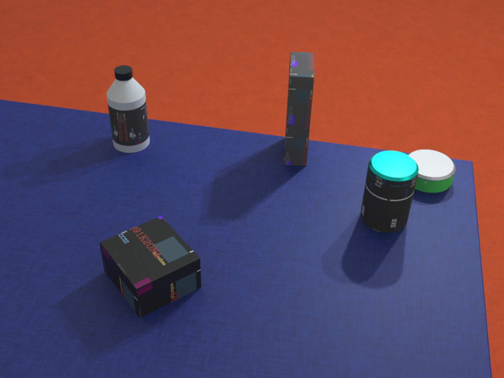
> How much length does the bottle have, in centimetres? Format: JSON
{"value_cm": 15.5}
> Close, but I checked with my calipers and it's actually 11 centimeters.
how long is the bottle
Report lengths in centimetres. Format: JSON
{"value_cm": 11}
